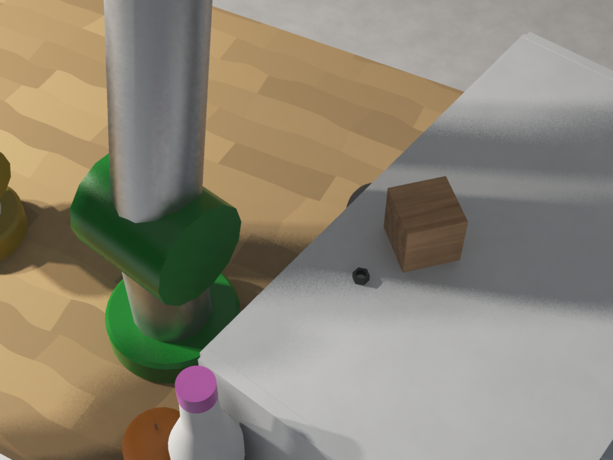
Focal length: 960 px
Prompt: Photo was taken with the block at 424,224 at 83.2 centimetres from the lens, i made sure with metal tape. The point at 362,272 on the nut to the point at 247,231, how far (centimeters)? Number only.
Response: 31.5

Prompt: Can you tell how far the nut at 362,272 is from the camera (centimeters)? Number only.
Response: 86.4

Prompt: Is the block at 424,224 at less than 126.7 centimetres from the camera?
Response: yep

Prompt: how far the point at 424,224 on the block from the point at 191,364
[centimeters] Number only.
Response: 31.3

